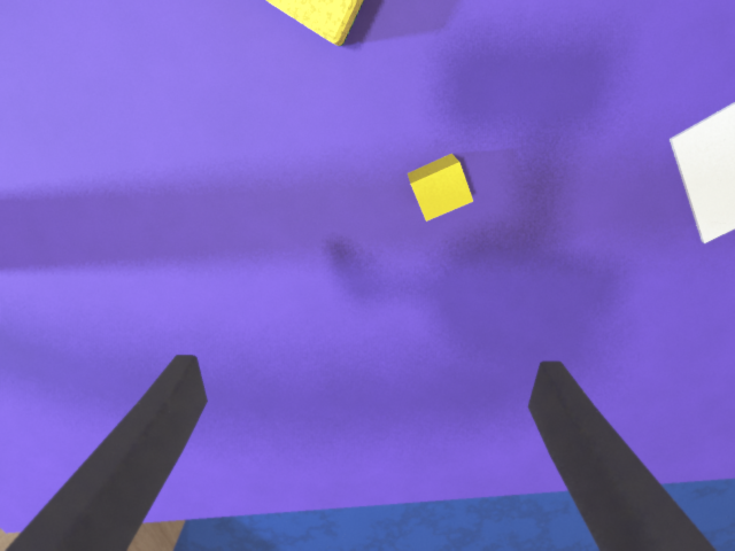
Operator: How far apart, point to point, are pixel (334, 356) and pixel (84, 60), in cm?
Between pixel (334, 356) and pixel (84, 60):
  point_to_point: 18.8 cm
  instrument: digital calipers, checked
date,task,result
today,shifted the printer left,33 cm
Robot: I get 18.8 centimetres.
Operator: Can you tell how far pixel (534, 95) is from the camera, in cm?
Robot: The depth is 17.7 centimetres.
